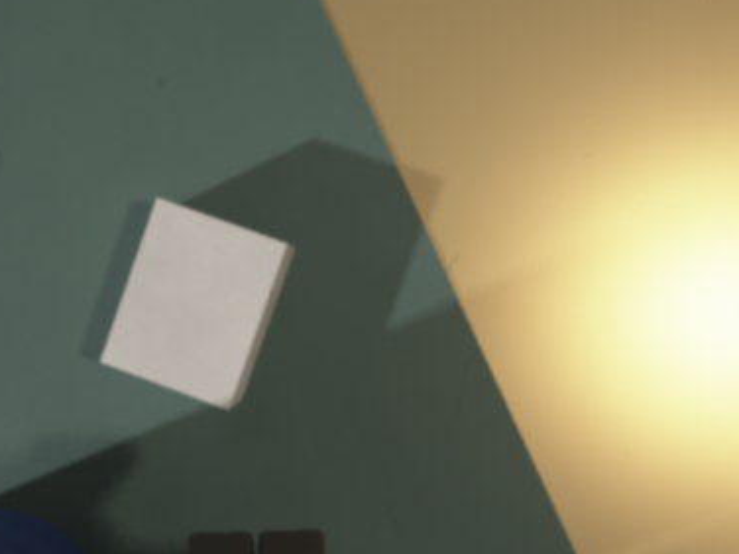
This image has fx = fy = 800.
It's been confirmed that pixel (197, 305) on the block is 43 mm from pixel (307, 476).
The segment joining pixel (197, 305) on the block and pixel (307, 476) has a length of 43 mm.
